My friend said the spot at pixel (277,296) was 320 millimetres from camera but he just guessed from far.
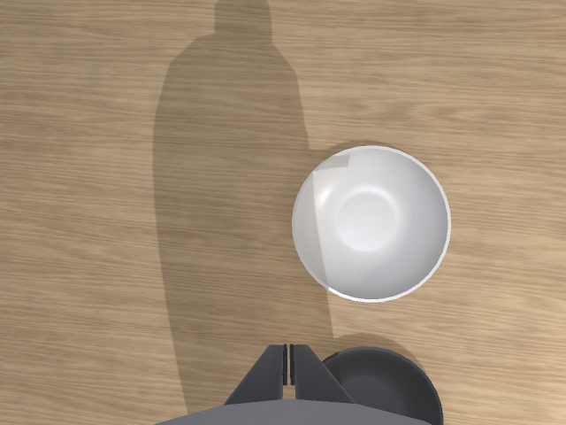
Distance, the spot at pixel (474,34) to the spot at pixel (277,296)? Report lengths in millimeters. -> ~348 millimetres
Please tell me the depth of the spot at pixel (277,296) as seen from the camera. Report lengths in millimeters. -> I'd say 422 millimetres.
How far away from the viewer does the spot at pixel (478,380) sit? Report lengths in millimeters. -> I'd estimate 405 millimetres.
